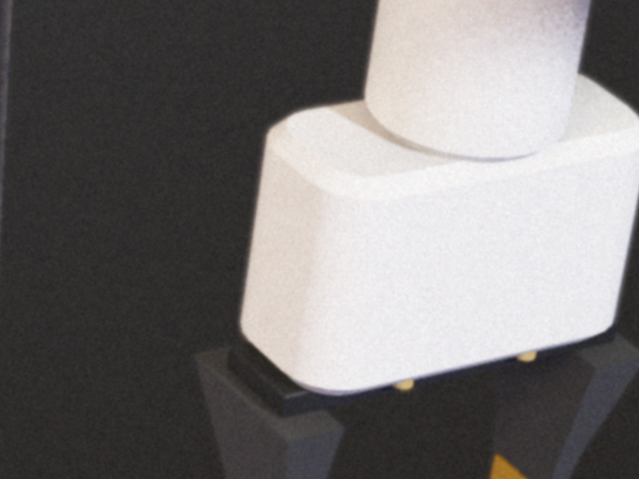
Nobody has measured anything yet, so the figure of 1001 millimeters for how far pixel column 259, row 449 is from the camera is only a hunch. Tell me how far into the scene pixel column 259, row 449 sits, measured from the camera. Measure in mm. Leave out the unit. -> 785
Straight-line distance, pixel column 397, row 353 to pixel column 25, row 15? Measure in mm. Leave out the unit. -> 3285
